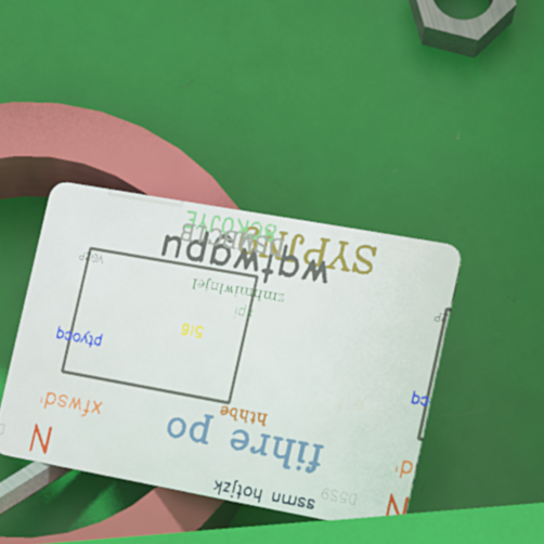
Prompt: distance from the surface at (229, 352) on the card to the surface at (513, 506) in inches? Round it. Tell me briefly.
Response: 4 inches

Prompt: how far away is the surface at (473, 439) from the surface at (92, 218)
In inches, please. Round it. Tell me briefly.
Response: Estimated: 3 inches.

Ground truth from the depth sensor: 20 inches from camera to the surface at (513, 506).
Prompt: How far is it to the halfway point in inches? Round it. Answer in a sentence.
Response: It works out to 10 inches.

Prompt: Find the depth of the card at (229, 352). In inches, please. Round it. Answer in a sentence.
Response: It's 24 inches away.

